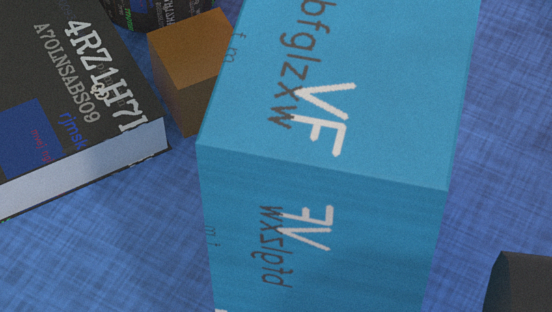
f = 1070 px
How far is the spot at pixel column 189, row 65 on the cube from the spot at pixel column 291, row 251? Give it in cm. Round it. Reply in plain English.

Measured point to point, the spot at pixel column 189, row 65 on the cube and the spot at pixel column 291, row 251 are 30 centimetres apart.

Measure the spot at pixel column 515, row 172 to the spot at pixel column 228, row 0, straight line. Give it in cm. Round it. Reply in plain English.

Measured in 3D, the distance from the spot at pixel column 515, row 172 to the spot at pixel column 228, row 0 is 20 centimetres.

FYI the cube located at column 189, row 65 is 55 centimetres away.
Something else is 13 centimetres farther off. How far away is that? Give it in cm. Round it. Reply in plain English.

That would be 68 centimetres.

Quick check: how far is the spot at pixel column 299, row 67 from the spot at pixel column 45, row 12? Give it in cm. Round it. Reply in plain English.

The direct distance between the spot at pixel column 299, row 67 and the spot at pixel column 45, row 12 works out to 37 centimetres.

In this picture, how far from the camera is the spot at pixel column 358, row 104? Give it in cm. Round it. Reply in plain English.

The z-distance from the camera to the spot at pixel column 358, row 104 is 24 centimetres.

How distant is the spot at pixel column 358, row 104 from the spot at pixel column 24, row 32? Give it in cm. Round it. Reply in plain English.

The segment joining the spot at pixel column 24, row 32 and the spot at pixel column 358, row 104 has a length of 38 centimetres.

